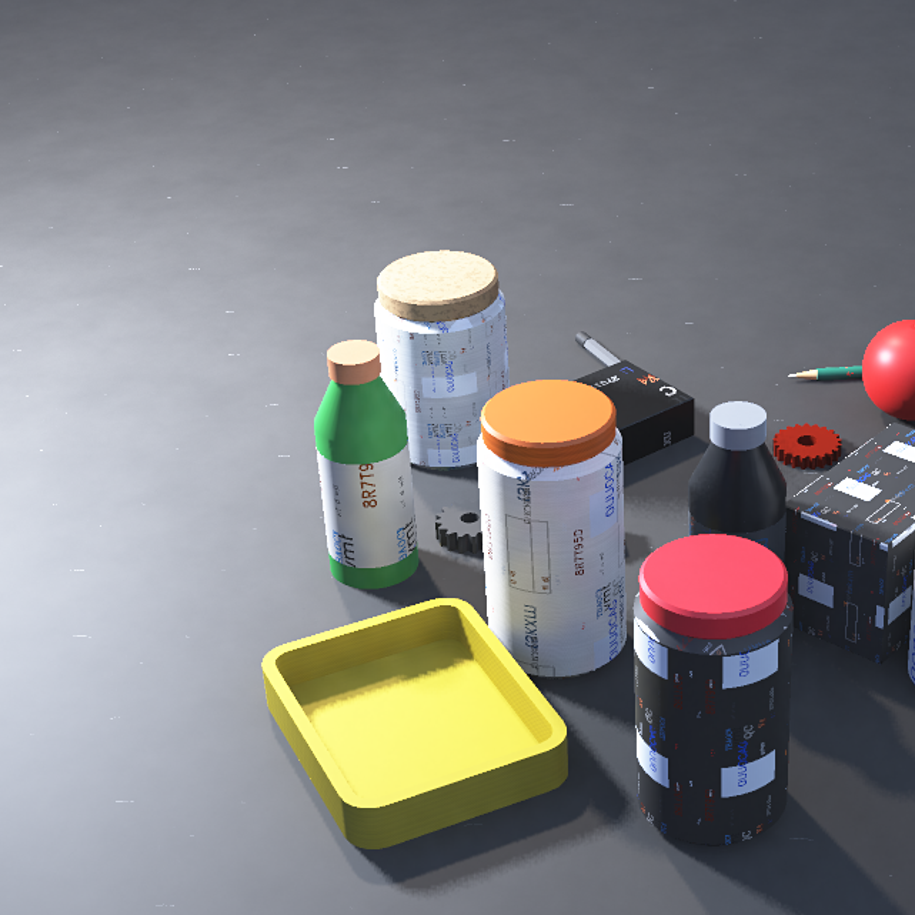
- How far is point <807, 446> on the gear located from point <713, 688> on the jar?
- 39.5 cm
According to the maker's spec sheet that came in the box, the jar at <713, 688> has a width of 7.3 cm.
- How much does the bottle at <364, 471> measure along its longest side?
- 15.1 cm
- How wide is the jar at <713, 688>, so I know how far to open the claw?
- 7.3 cm
